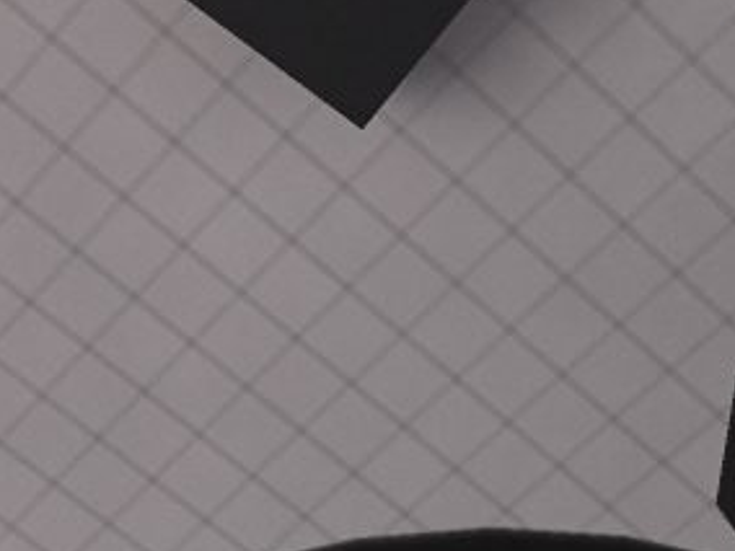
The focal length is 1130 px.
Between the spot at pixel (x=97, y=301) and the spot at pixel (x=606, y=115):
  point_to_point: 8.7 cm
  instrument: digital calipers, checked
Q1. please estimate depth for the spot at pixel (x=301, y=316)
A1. 18.9 cm

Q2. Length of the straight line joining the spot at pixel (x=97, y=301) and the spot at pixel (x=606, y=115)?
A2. 8.7 cm

